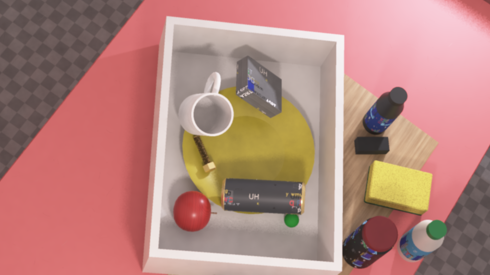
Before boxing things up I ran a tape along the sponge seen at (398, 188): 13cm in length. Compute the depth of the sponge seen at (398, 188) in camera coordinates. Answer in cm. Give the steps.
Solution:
Real size = 13.0 cm (as stated)
Endpoints: (366, 180), (429, 195)
Size in the image = sqrt((429 - 366)^2 + (195 - 180)^2) = 65 px
Focal length ≈ 1130 px
Depth = focal length * real size / size in the image = 1130 * 13.0 / 65 = 226.0 cm
